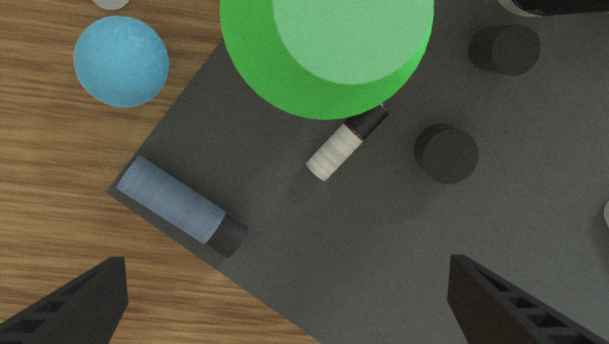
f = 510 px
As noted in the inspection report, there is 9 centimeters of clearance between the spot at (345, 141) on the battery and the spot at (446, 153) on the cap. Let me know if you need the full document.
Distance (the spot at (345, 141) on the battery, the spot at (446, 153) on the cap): 9 centimeters
